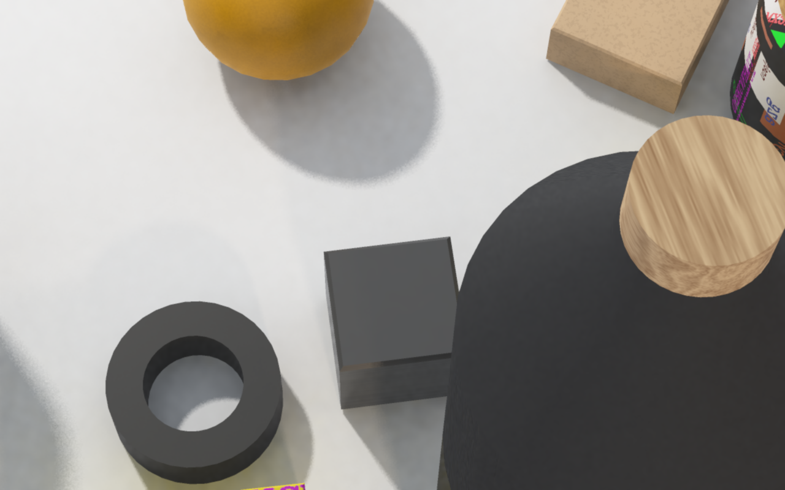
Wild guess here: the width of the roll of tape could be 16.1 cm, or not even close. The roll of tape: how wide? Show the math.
Distance ≈ 68.5 cm
Opposite edges: (109, 409), (280, 375)
Size in the image = √((280 − 109)² + (409 − 375)²) = 174 px
Focal length ≈ 2160 px
Real size = distance × size in the image / focal length = 68.5 × 174 / 2160 = 5.5 cm
